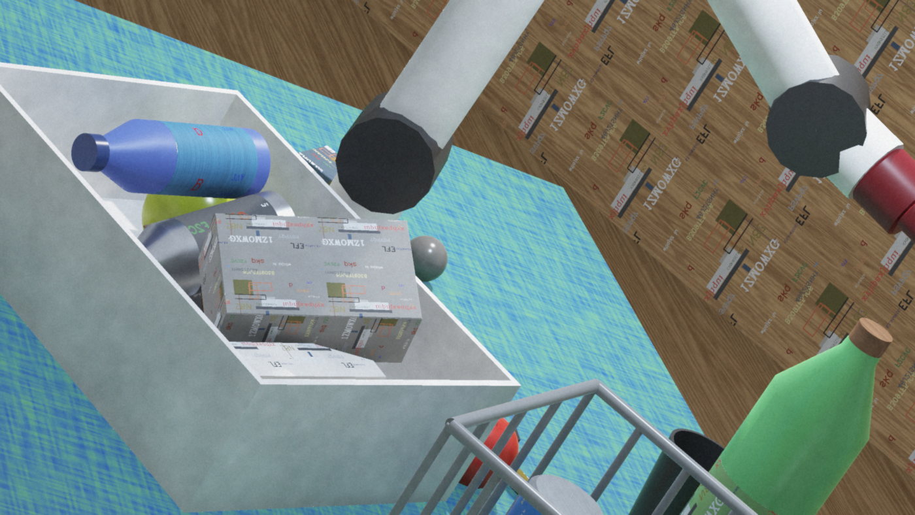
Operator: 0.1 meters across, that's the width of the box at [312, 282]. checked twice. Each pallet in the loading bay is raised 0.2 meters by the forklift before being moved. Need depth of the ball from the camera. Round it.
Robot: 2.7 meters
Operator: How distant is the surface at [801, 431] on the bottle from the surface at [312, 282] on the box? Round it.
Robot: 0.4 meters
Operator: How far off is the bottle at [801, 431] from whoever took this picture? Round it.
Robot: 2.2 meters
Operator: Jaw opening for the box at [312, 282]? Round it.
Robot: 0.1 meters
